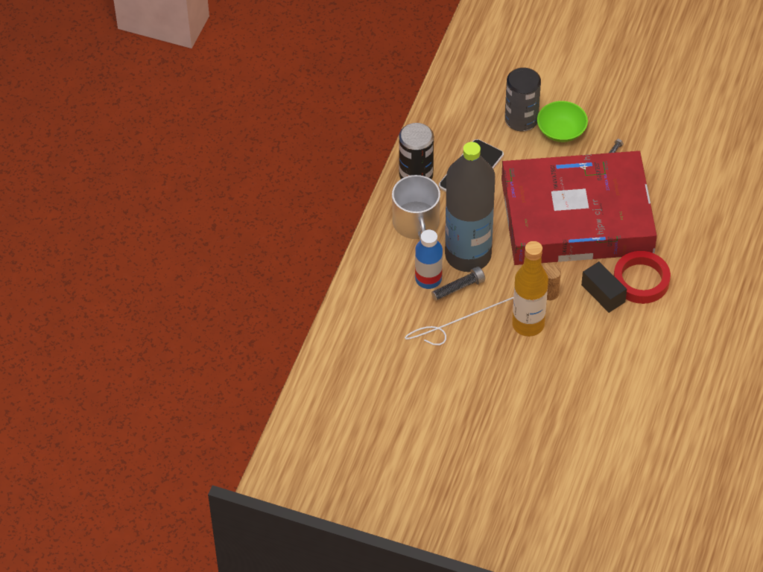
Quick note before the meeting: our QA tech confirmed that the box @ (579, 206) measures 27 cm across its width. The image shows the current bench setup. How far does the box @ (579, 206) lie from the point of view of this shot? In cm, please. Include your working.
Actual span ~ 27.0 cm (from the question)
Endpoints: (507, 213), (649, 202)
Apparent span = sqrt((649 - 507)**2 + (213 - 202)**2) = 142 px
Focal length ~ 2340 px
Depth = focal length * actual span / apparent span = 2340 * 27.0 / 142 = 444.9 cm
